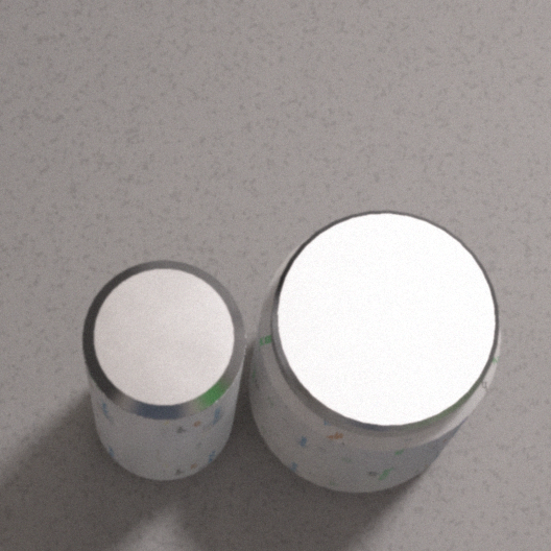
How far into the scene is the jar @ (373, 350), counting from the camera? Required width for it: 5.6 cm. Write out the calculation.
Real size ~ 8.0 cm
Opposite edges: (274, 276), (464, 422)
Size in the image = sqrt((464 - 274)**2 + (422 - 276)**2) = 240 px
Focal length ~ 2100 px
Distance from the camera = focal length * real size / size in the image = 2100 * 8.0 / 240 = 70.0 cm
